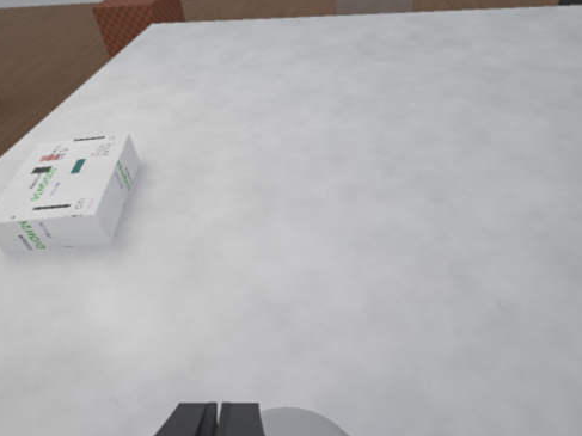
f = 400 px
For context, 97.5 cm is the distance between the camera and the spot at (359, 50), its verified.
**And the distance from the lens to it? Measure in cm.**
97.5 cm

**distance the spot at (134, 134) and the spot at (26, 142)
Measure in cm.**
around 22.1 cm

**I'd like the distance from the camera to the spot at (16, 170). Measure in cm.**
around 70.1 cm

